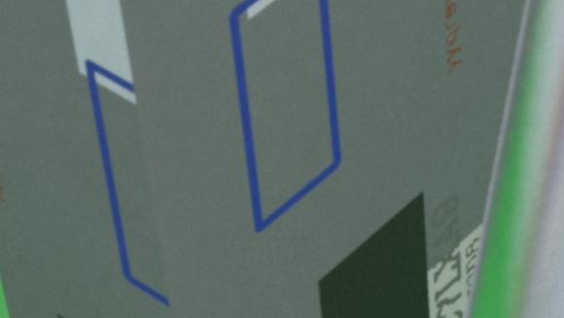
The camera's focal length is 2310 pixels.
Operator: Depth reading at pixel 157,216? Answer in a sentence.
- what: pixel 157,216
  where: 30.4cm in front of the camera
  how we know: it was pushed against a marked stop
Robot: No need to estimate: it's 30.4cm.
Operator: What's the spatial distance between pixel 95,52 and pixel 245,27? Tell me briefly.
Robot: 2.2cm
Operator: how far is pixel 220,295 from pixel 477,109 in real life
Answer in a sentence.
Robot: It comes to 5.8cm.
